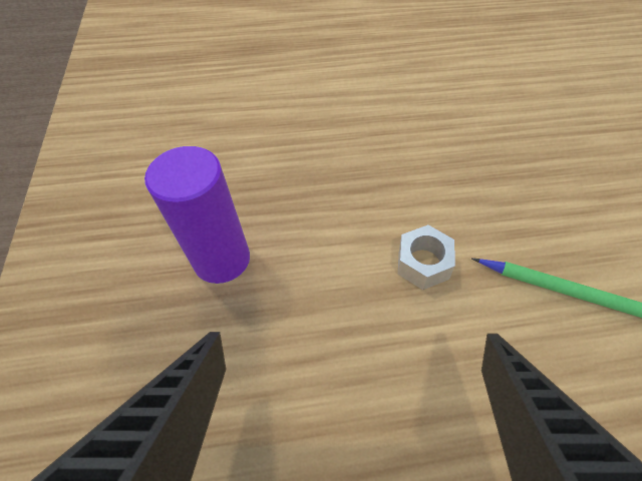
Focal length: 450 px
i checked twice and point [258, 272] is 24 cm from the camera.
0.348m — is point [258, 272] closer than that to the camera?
yep
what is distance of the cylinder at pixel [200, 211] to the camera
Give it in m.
0.187m
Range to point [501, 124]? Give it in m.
0.294m
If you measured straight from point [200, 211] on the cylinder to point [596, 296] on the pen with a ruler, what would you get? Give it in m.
0.194m
